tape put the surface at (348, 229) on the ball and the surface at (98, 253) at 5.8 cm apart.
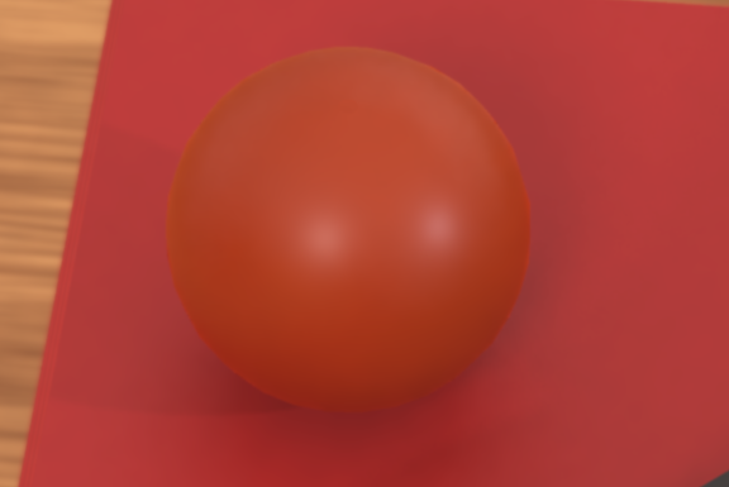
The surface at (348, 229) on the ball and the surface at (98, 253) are 5.8 cm apart.
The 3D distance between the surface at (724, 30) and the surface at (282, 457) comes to 9.2 cm.
